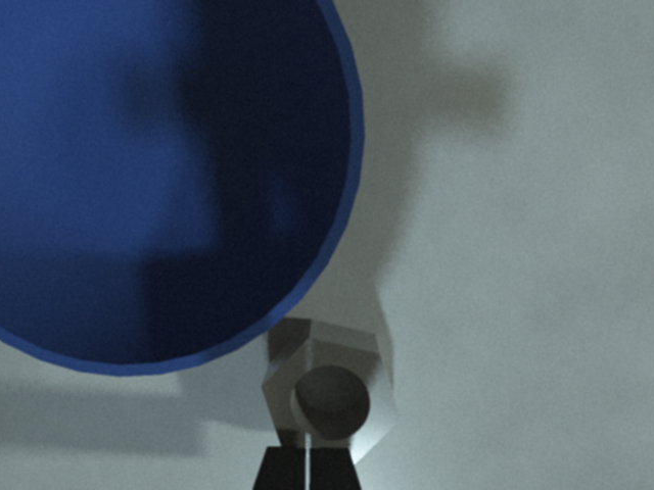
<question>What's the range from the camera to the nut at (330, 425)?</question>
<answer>Somewhere near 15 cm.</answer>
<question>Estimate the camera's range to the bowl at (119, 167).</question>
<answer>Close to 14.5 cm.</answer>
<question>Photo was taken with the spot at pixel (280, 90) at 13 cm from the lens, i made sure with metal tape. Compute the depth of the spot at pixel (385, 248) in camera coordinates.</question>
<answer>Depth: 14.4 cm.</answer>
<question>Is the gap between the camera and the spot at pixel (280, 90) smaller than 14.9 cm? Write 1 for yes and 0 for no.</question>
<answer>1</answer>
